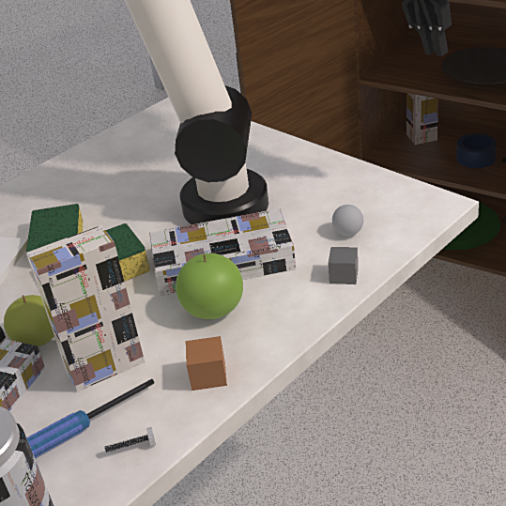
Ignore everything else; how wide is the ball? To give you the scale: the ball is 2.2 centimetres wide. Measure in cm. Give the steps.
Actual size ≈ 2.2 cm (given)
No estimate is needed, so the answer is 2.2 cm.
